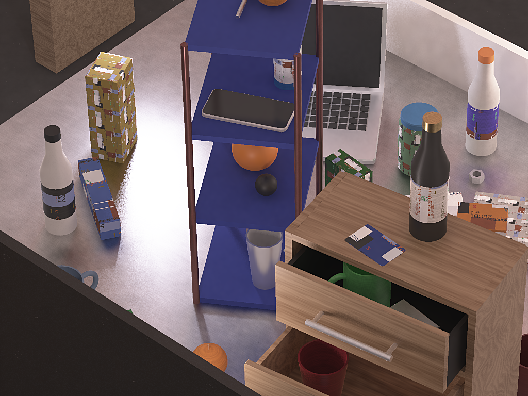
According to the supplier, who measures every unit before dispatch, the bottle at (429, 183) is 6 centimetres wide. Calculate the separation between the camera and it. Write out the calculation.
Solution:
Real size = 6.0 cm (given)
Edges: (411, 176), (448, 177)
Size in pixels = √((448 − 411)² + (177 − 176)²) = 37 px
Focal length ≈ 2410 px
Distance from the camera = focal length × real size / size in pixels = 2410 × 6.0 / 37 = 390.8 cm
